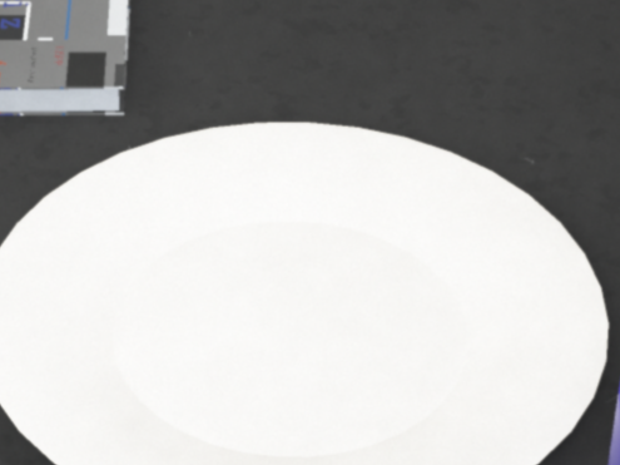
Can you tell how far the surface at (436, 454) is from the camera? About 70.7 cm.
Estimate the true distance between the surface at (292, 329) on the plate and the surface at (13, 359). About 10 cm.
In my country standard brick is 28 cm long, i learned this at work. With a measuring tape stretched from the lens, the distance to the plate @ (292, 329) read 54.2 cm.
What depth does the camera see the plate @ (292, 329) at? 54.2 cm.
